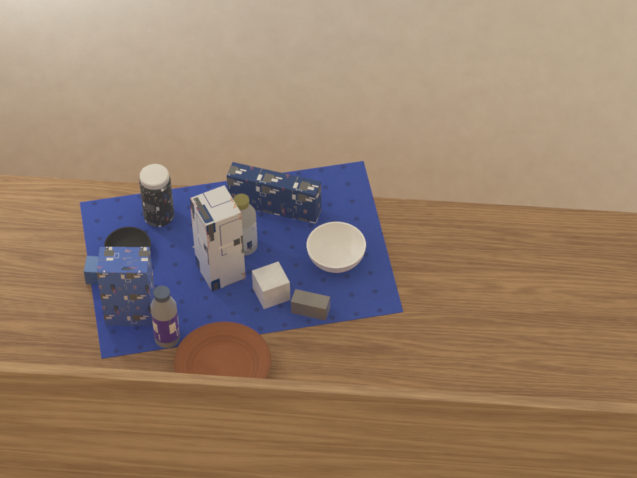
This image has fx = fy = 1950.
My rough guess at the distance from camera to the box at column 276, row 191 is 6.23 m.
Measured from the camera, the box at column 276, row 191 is 3.81 m away.
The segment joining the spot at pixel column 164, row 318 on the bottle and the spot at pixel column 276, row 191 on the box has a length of 0.38 m.
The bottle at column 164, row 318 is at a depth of 3.59 m.
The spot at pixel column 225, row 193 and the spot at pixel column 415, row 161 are 0.77 m apart.
